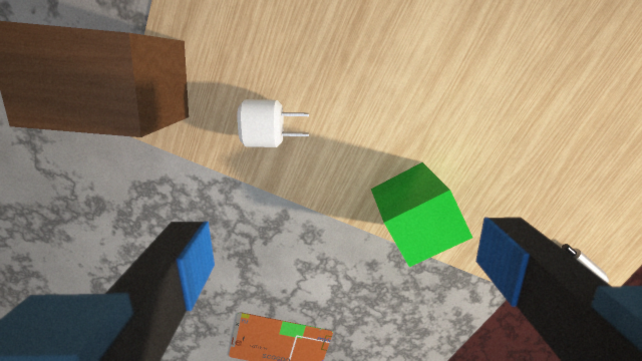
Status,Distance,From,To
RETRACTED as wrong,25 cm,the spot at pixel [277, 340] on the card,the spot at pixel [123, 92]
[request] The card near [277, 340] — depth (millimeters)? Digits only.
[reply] 285
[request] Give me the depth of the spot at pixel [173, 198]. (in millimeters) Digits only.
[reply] 237
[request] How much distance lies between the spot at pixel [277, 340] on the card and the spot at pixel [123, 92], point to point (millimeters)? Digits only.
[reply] 236
